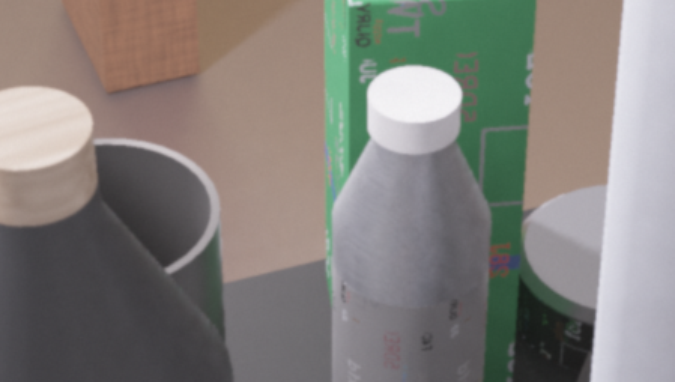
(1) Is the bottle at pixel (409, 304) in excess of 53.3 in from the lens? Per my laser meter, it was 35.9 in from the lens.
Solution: no
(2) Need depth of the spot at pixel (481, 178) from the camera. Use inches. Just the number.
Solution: 38
